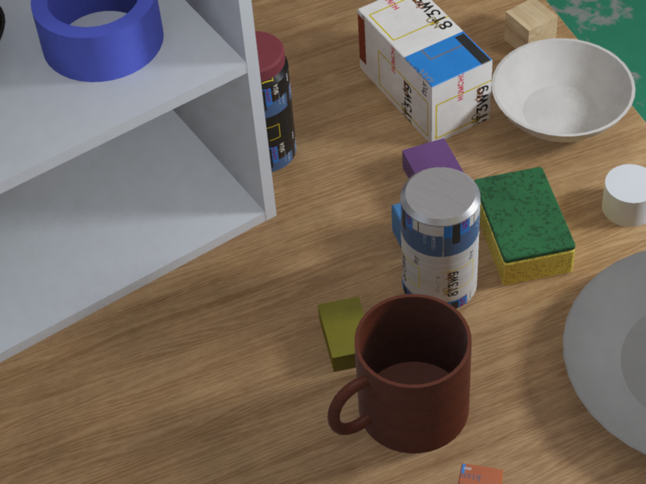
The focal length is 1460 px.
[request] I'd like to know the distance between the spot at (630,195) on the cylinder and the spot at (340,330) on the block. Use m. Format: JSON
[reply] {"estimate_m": 0.29}
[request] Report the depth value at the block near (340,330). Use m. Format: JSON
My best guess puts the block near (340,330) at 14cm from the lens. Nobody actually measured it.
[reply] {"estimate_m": 1.25}
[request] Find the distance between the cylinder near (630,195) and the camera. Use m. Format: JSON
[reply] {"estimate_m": 1.31}
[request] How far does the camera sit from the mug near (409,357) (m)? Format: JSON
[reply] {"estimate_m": 1.24}
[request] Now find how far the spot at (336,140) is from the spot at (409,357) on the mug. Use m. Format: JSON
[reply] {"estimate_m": 0.28}
